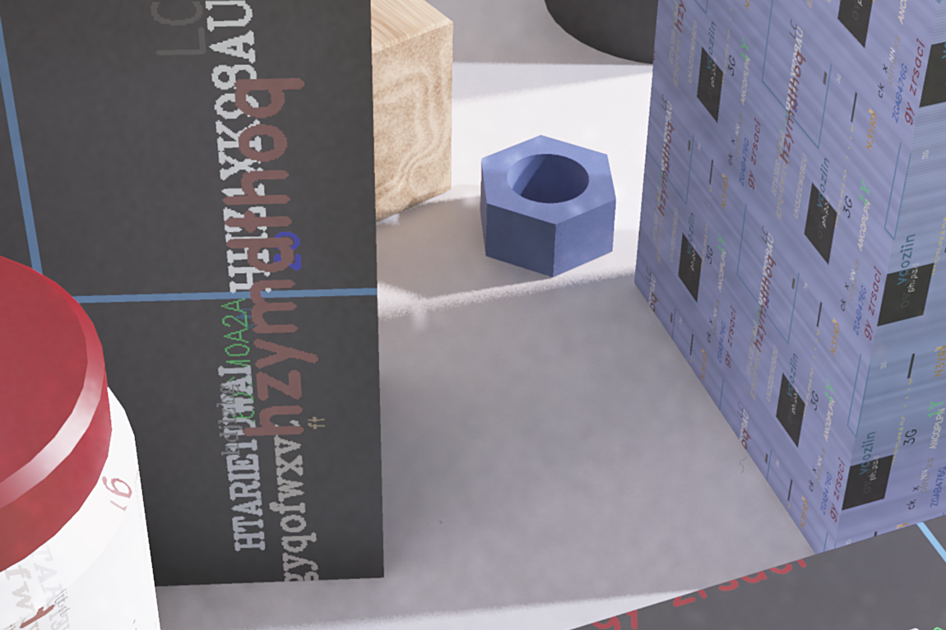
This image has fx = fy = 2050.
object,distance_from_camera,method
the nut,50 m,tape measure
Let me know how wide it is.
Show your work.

50 m can't be right, so I'll go by the picture.
Depth ≈ 50.2 cm
Edge pixels: (480, 206), (615, 206)
Apparent size = 615 - 480 = 135 px
Real size = depth · apparent size / focal length = 50.2 · 135 / 2050 = 3.3 cm
